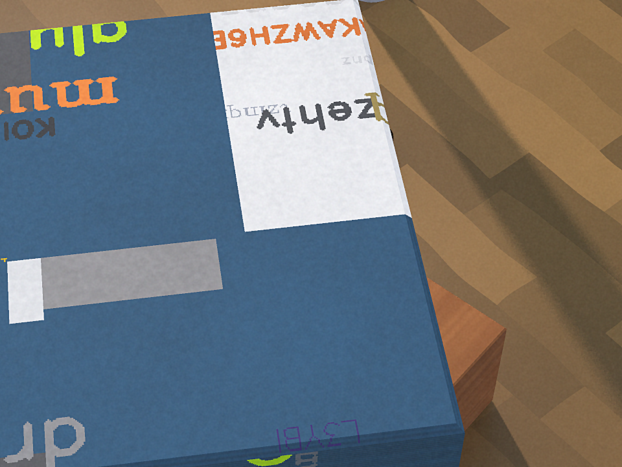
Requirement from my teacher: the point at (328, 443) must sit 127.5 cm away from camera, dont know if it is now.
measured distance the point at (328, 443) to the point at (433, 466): 1.3 cm
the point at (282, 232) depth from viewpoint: 16.5 cm
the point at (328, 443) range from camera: 14.9 cm
